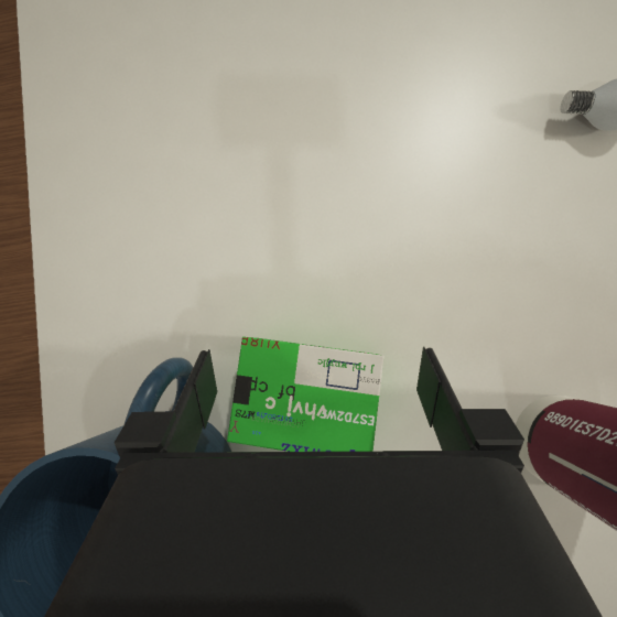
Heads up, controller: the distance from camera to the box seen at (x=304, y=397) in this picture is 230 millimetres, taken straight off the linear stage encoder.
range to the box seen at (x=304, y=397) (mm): 230
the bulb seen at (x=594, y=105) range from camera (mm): 256
